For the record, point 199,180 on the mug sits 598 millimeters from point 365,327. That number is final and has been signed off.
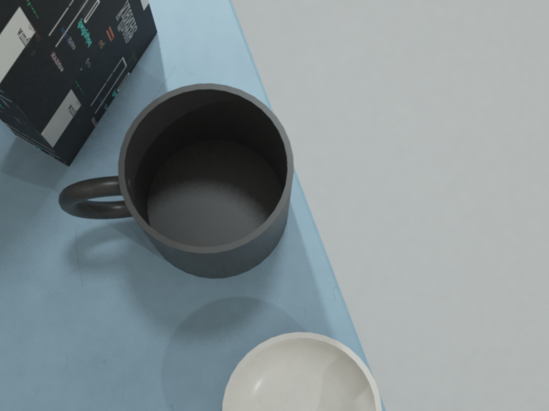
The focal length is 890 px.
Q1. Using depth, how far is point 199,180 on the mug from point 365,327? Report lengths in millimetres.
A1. 598 millimeters

